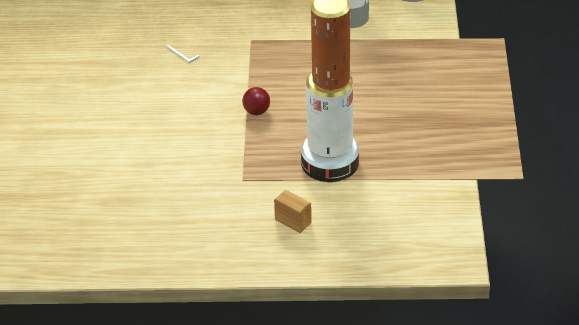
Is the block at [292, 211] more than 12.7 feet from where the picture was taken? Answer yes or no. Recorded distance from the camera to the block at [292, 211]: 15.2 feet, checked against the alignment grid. yes
